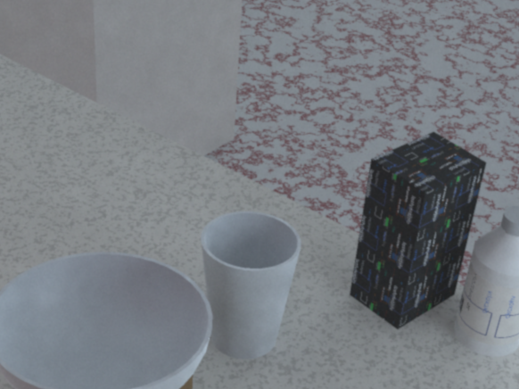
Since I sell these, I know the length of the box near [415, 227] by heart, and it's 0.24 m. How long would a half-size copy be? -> 0.12 m
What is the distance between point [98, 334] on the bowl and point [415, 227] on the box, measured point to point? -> 0.377 m
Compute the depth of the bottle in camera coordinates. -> 1.176 m
